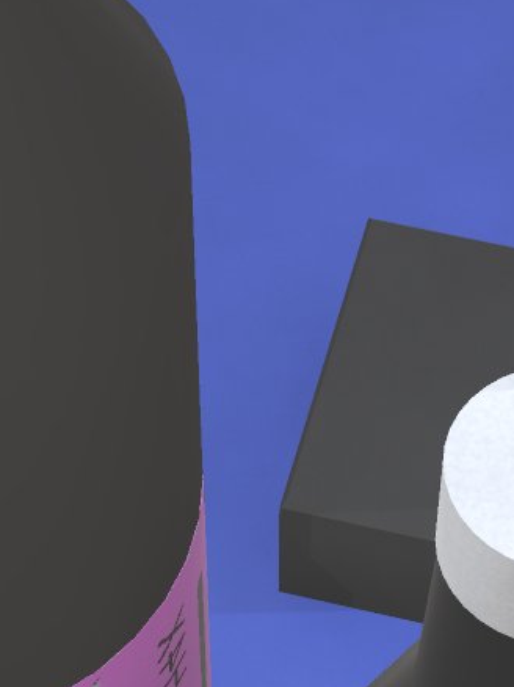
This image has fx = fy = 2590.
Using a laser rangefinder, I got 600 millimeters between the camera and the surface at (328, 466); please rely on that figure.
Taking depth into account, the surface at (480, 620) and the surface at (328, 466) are 252 millimeters apart.
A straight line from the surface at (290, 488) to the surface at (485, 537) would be 263 millimeters long.
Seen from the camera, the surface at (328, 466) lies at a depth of 600 millimeters.
